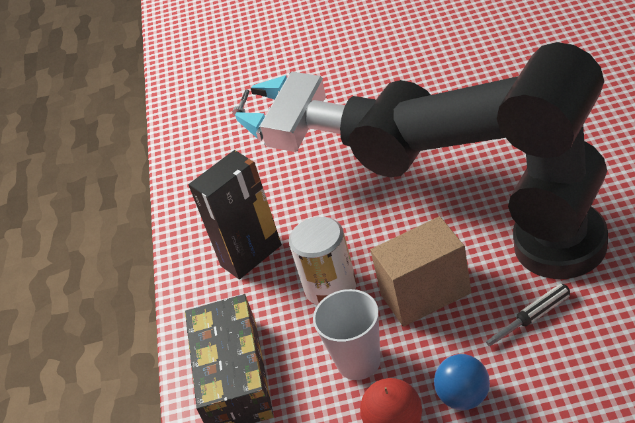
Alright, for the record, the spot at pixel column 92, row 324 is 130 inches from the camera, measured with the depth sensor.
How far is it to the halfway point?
65 inches.

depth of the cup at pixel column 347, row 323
62.7 inches.

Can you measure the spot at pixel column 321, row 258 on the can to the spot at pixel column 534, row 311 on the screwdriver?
13.6 inches.

